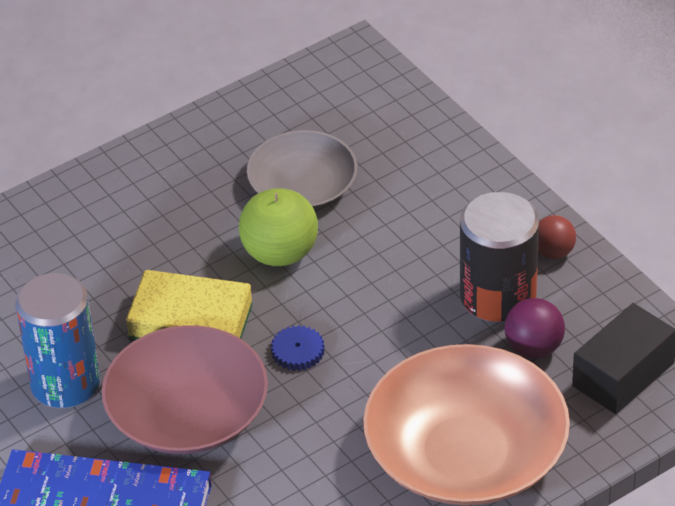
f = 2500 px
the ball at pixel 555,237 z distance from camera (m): 2.43
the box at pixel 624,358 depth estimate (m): 2.3
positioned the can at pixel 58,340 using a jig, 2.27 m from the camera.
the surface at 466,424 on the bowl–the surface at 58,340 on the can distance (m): 0.38
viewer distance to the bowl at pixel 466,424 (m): 2.31
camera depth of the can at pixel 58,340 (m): 2.27
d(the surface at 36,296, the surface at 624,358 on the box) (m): 0.54
